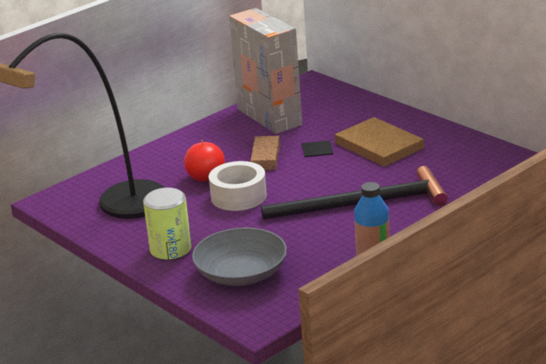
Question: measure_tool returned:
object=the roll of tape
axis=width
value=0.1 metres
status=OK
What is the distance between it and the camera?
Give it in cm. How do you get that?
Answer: Actual span = 10.0 cm (from the question)
Edge pixels: (210, 188), (265, 183)
Apparent span = sqrt((265 - 210)**2 + (188 - 183)**2) = 55 px
Focal length ~ 1310 px
Depth = focal length * actual span / apparent span = 1310 * 10.0 / 55 = 238.2 cm
